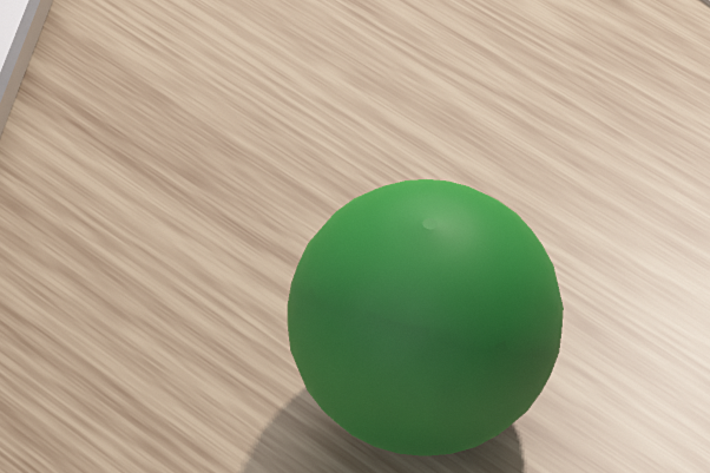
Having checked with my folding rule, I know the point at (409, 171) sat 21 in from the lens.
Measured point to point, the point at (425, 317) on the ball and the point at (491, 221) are 1 in apart.
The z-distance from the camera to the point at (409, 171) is 21 in.
